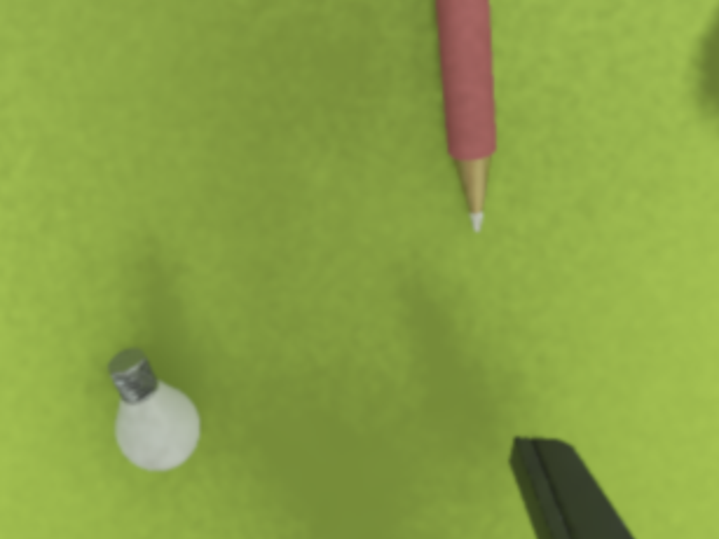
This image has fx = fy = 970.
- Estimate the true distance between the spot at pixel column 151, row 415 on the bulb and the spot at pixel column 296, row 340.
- Looks like 5cm.
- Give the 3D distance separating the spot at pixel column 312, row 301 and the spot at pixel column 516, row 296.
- I get 6cm.
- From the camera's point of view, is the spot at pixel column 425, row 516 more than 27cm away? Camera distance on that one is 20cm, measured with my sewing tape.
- no
